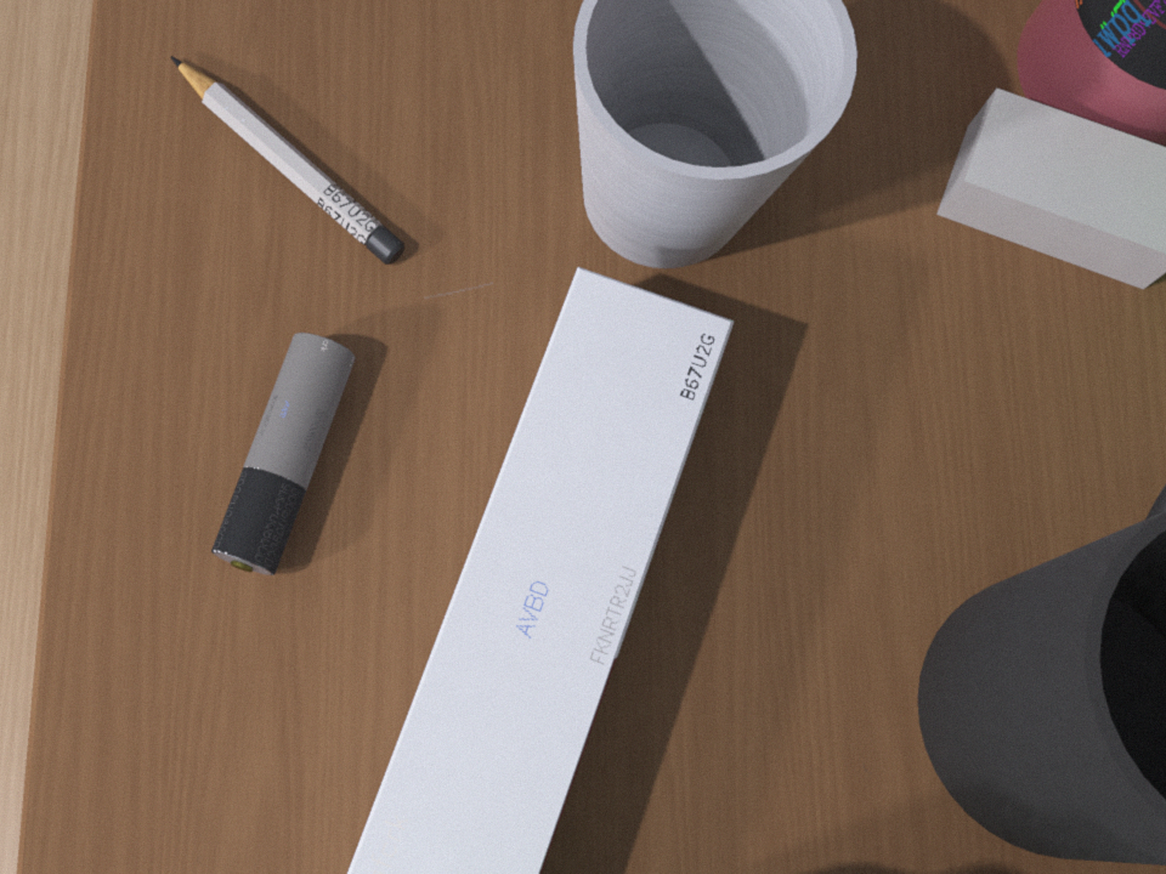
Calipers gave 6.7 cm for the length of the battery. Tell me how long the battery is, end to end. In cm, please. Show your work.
Real size = 6.7 cm, as given
Answer: 6.7 cm
